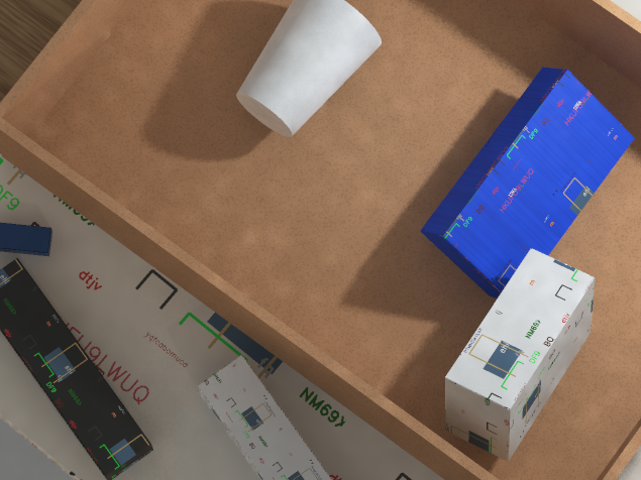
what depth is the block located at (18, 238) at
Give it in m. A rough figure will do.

2.1 m

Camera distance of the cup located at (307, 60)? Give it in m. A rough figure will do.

2.1 m

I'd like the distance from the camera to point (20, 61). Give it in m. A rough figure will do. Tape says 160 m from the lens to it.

About 2.1 m, going by the photo. Is 160 m a typo?

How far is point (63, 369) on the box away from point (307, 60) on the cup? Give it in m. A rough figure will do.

0.3 m

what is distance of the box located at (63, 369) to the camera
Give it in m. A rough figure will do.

2 m

